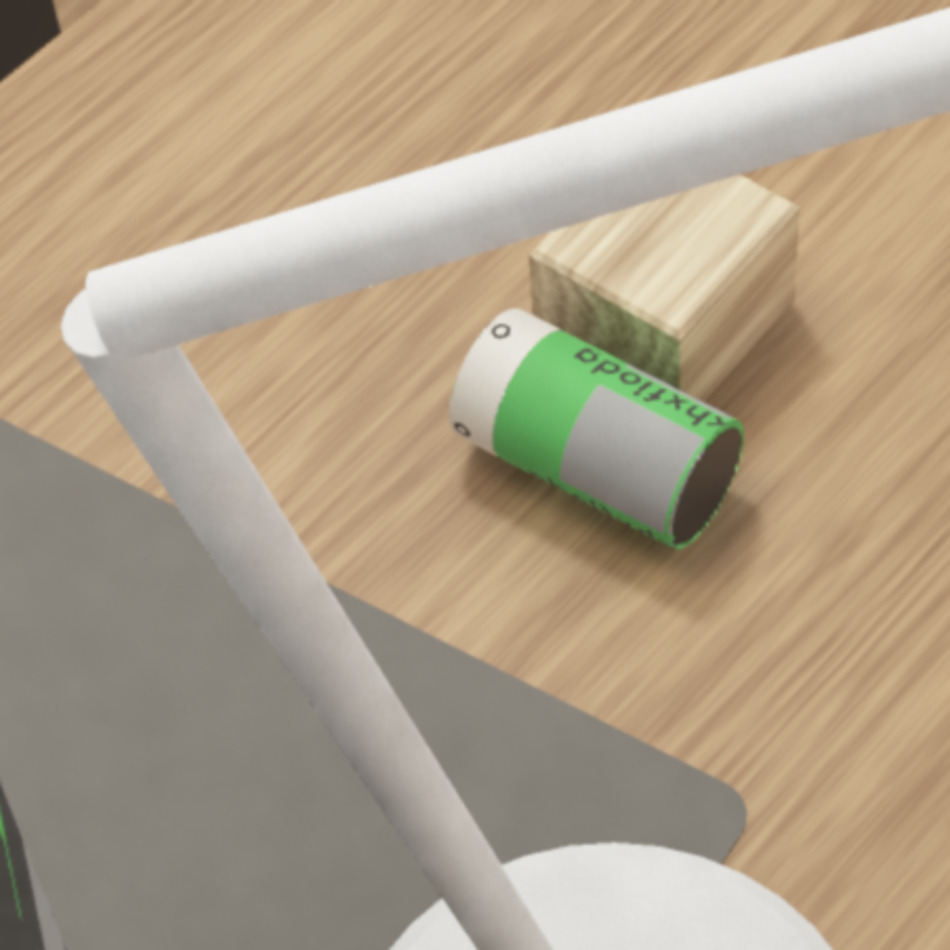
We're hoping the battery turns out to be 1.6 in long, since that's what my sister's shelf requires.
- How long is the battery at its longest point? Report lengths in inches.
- 2.6 in
